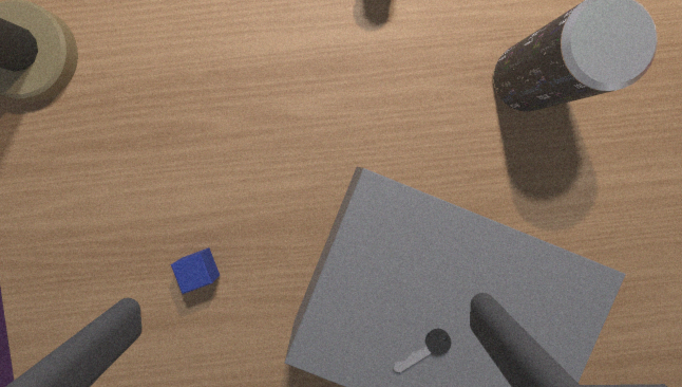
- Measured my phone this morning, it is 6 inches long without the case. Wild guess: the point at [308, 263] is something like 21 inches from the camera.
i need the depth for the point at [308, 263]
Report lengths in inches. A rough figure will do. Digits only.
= 16
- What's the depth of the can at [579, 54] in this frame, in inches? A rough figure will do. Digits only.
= 11
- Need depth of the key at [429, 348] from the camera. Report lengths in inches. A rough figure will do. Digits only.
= 13
